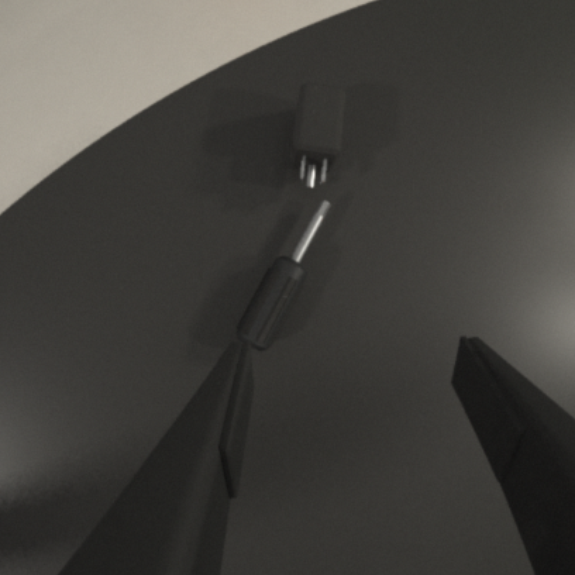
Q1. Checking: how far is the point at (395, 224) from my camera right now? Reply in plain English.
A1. 0.26 m from the camera.

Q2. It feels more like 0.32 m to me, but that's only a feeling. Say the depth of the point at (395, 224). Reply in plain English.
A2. 0.26 m, roughly.

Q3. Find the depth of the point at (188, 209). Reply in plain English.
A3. Roughly 0.251 m.

